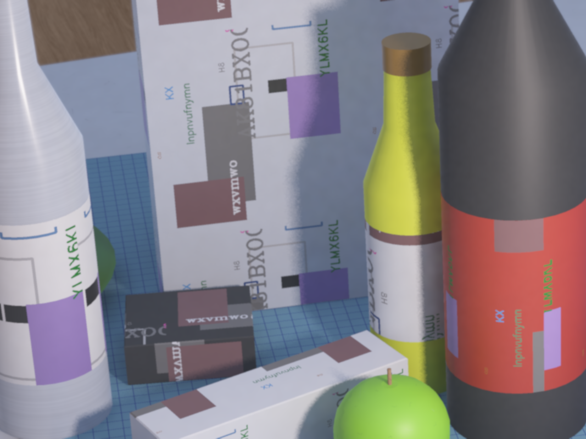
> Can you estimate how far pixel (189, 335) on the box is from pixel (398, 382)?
Around 19.1 cm.
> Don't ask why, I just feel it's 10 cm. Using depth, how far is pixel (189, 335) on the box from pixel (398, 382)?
Around 19.1 cm.
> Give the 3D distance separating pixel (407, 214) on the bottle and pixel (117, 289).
Around 29.6 cm.
